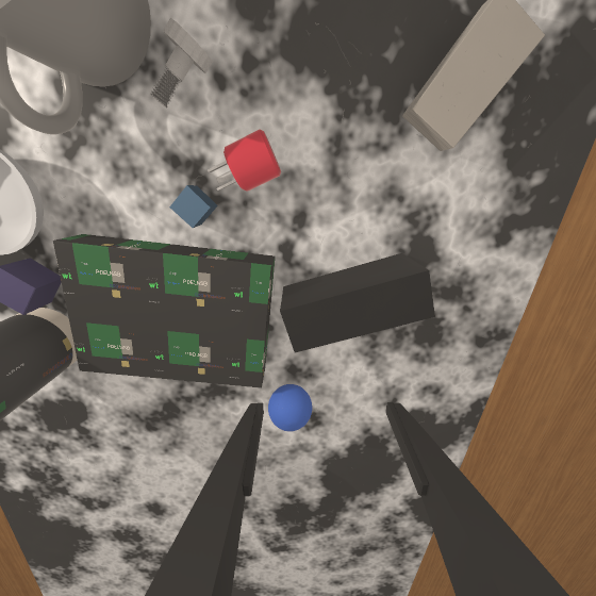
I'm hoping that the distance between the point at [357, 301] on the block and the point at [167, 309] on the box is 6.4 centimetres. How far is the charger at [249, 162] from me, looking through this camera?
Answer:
18.1 centimetres
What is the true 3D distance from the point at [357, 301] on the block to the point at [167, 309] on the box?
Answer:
14.7 centimetres
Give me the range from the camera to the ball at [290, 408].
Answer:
25.2 centimetres
